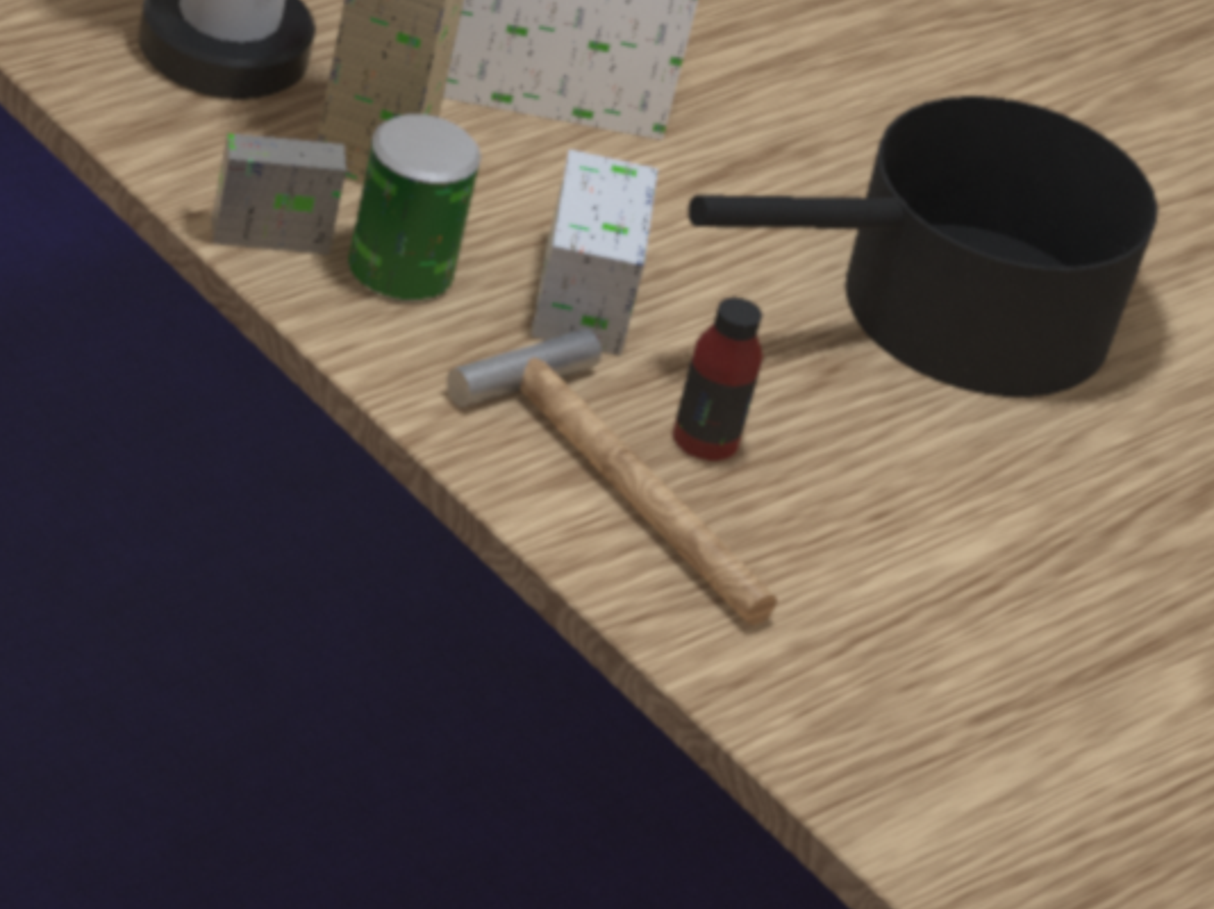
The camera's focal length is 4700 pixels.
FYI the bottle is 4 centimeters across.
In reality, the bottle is 4 centimeters wide.
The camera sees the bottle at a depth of 284 centimeters.
